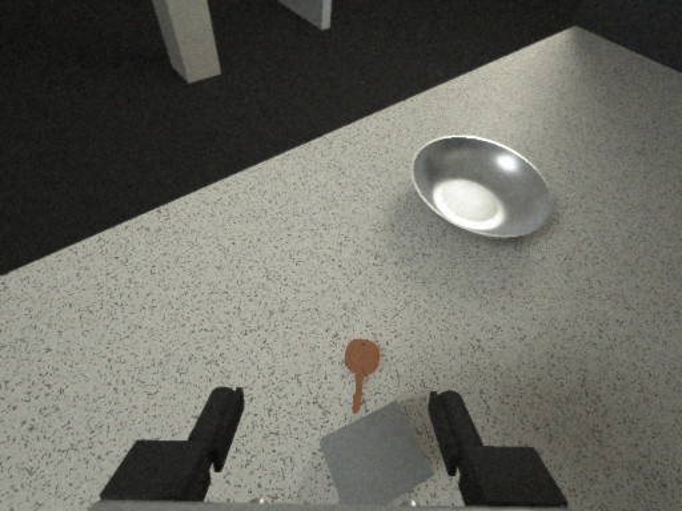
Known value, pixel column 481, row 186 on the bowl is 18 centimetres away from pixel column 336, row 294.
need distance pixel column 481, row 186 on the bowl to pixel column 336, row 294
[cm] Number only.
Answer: 18
